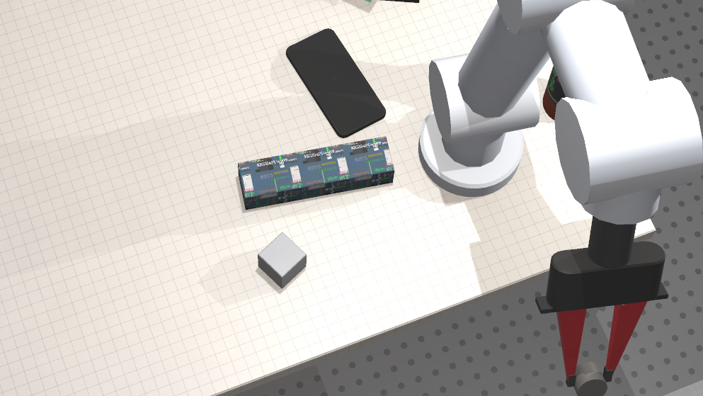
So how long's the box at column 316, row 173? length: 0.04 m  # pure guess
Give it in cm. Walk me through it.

Depth ≈ 197.6 cm
Endpoints: (241, 186), (391, 159)
Apparent size = √((391 - 241)² + (186 - 159)²) = 152 px
Focal length ≈ 1590 px
Physical size = depth × apparent size / focal length = 197.6 × 152 / 1590 = 18.9 cm
